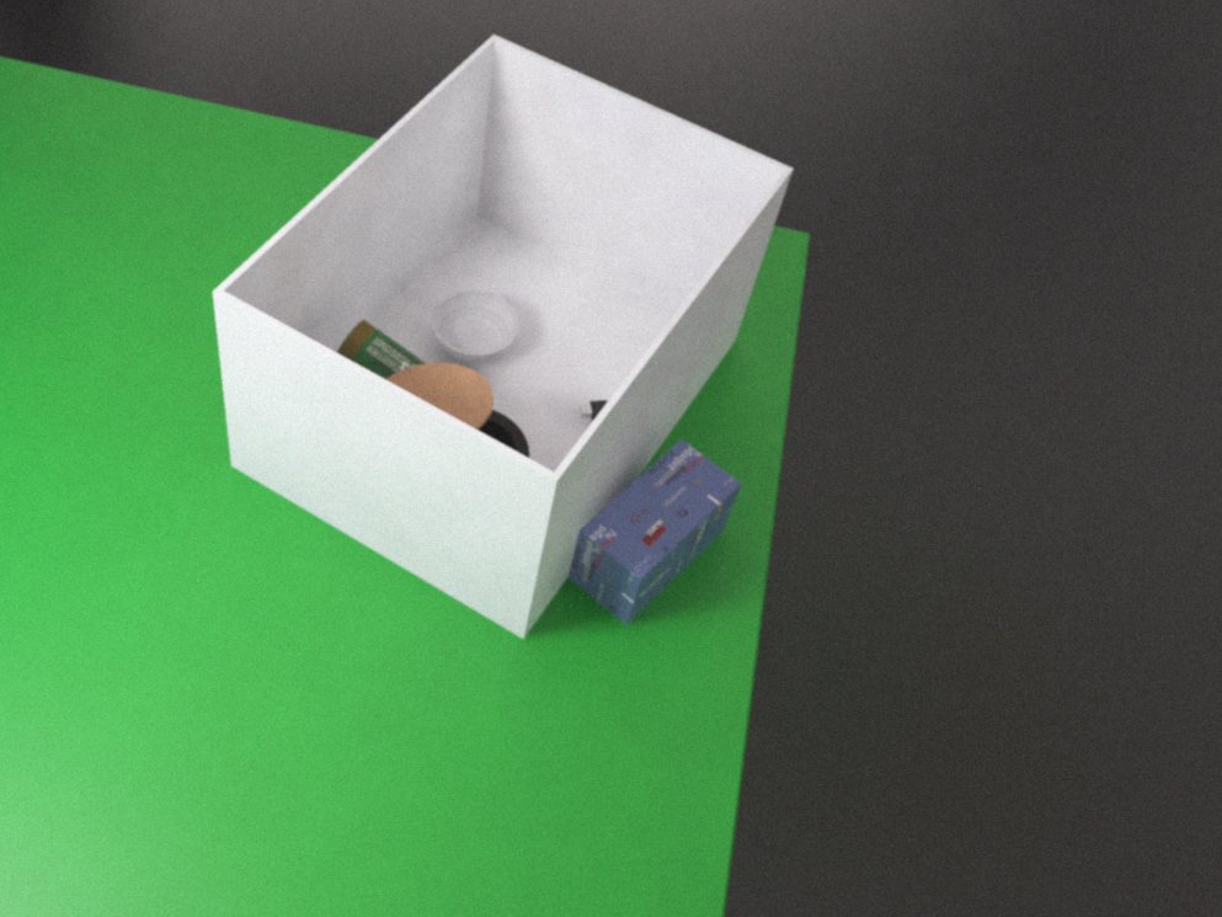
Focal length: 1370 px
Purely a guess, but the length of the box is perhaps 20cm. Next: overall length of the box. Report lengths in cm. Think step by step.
Depth ≈ 113.5 cm
Edge pixels: (587, 592), (717, 466)
Size in the image = √((717 - 587)² + (592 - 466)²) = 181 px
Real size = depth × size in the image / focal length = 113.5 × 181 / 1370 = 15.0 cm
